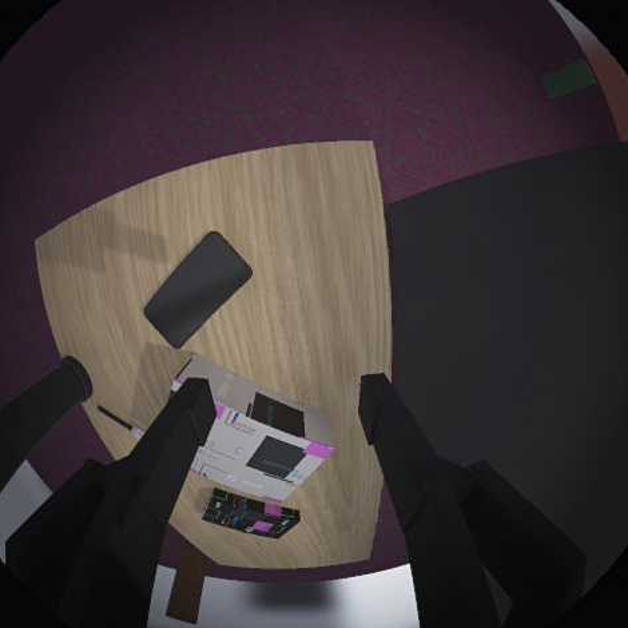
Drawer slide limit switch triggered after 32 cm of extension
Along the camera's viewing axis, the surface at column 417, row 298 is 81 cm out.
